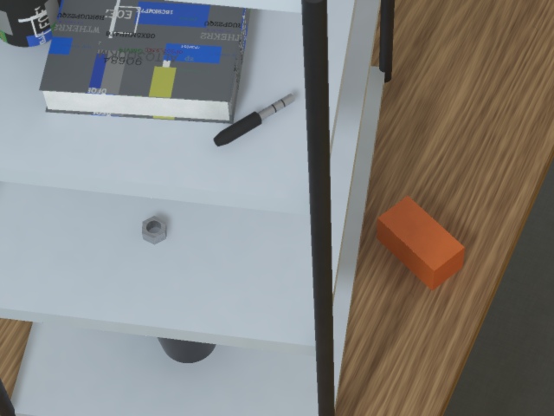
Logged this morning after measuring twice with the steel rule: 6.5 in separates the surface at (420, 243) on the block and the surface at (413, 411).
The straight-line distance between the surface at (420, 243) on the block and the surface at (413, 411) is 6.5 in.
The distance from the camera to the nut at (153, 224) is 46.4 in.
